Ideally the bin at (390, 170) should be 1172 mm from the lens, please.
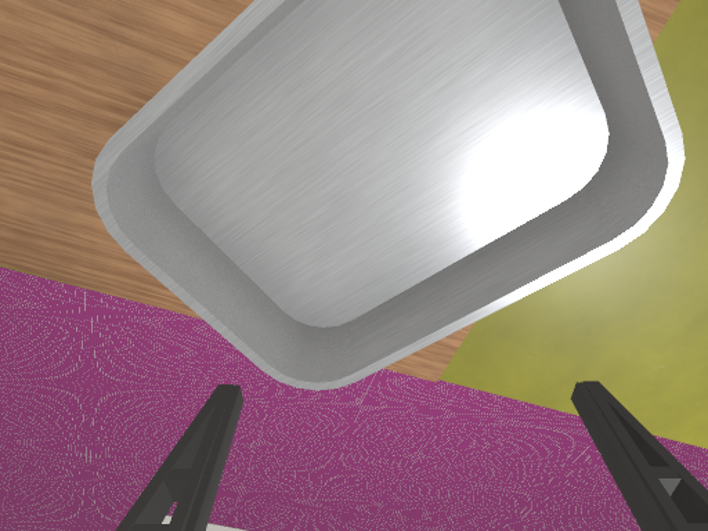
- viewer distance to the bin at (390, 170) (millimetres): 267
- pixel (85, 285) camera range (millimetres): 322
